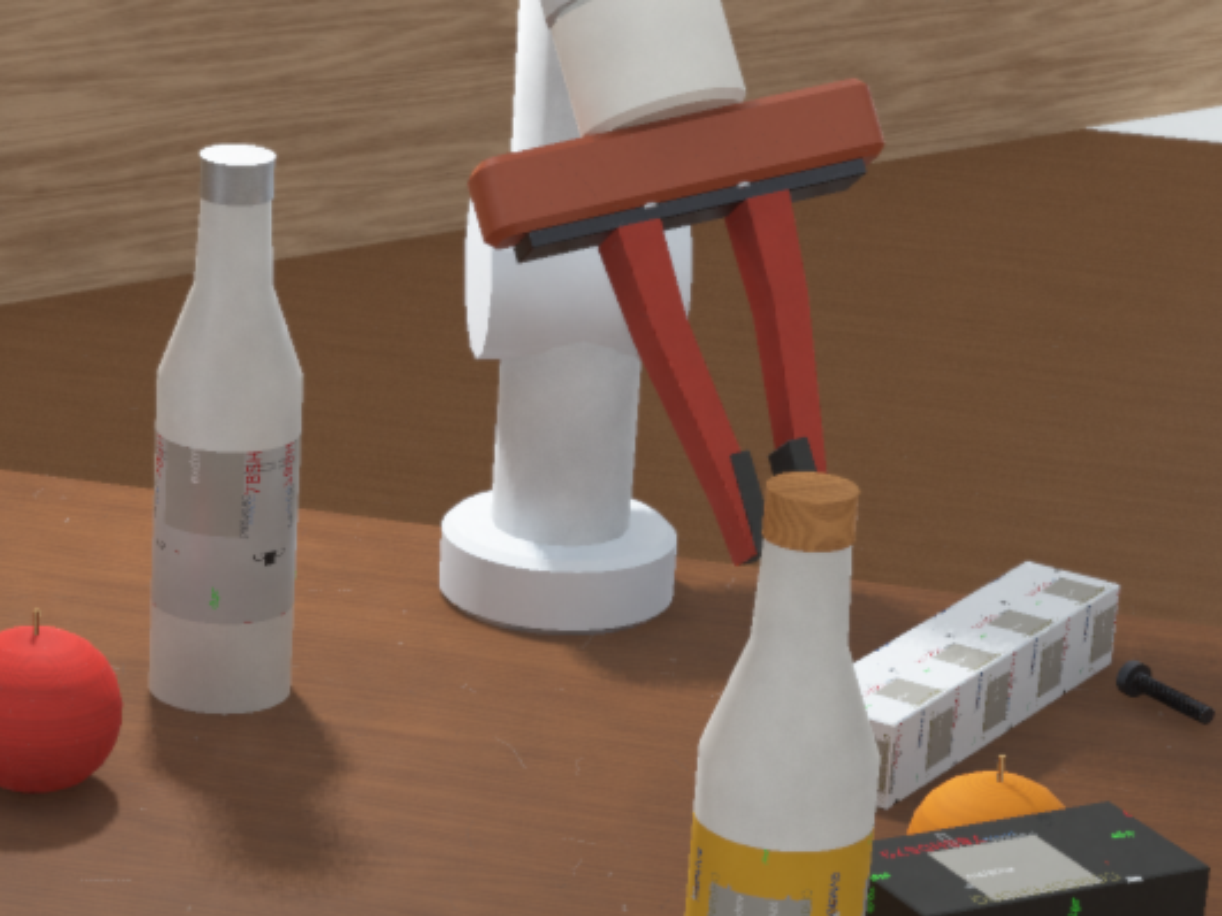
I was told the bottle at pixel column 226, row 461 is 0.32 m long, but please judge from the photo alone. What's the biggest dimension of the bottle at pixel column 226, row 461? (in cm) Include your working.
Depth ≈ 182.0 cm
Endpoints: (217, 712), (238, 147)
Span in pixels = √((238 − 217)² + (712 − 147)²) = 565 px
Focal length ≈ 4460 px
Physical span = depth × span in pixels / focal length = 182.0 × 565 / 4460 = 23.1 cm
